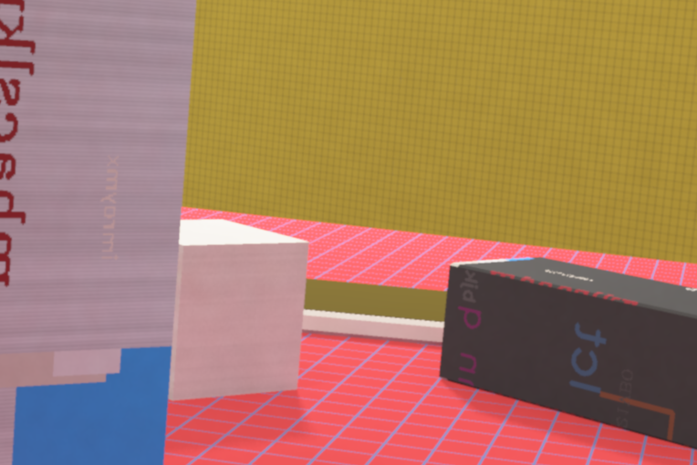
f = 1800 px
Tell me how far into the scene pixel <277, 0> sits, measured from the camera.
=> 455.8 cm
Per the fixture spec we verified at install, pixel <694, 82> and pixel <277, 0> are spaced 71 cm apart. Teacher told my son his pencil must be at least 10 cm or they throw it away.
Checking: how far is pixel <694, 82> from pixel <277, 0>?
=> 71 cm
